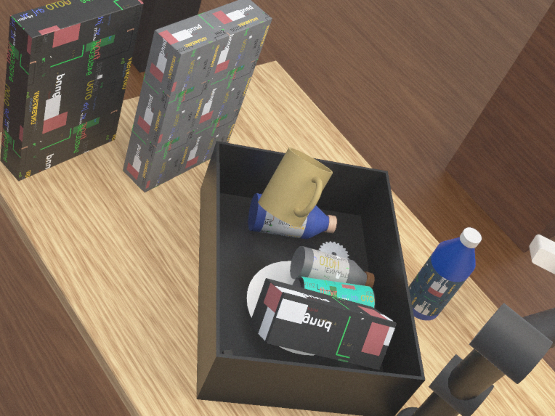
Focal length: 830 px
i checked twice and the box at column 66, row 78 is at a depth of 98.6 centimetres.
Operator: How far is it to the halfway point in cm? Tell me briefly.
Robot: That comes to 49.3 centimetres.
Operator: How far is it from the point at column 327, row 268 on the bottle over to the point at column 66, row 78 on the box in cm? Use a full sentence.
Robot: From the point at column 327, row 268 on the bottle to the point at column 66, row 78 on the box it is 39 centimetres.
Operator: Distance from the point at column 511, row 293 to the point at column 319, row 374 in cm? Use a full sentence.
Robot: The straight-line distance between the point at column 319, row 374 and the point at column 511, row 293 is 141 centimetres.
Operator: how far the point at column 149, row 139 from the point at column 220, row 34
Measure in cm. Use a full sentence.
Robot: The segment joining the point at column 149, row 139 and the point at column 220, row 34 has a length of 16.6 centimetres.
